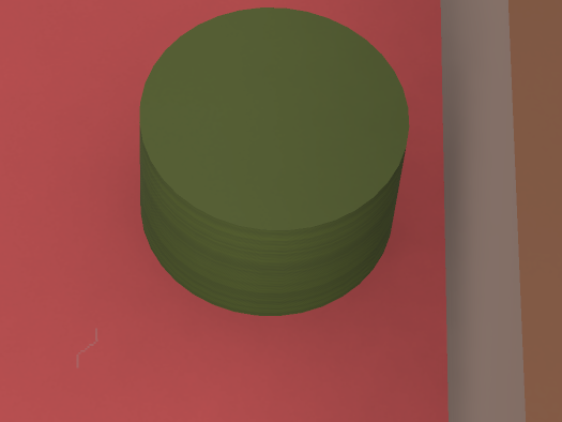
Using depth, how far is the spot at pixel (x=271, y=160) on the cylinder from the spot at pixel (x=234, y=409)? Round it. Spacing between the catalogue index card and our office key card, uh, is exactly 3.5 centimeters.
4 centimeters
